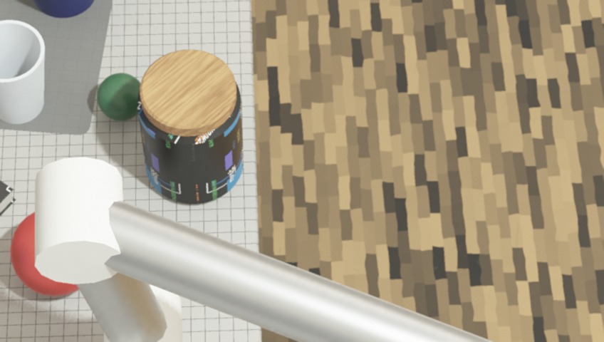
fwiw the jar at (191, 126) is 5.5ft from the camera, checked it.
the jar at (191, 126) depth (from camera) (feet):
5.5
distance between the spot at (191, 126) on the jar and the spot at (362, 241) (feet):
3.8
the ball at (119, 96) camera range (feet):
5.9
